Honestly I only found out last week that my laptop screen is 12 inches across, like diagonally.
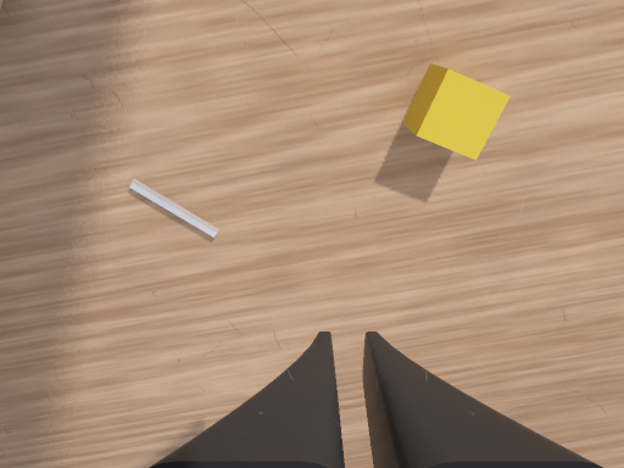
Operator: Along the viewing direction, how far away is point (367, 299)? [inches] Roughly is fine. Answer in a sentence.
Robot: I'd say 9 inches.
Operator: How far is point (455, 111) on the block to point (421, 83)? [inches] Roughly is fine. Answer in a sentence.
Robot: I'd say 1 inch.
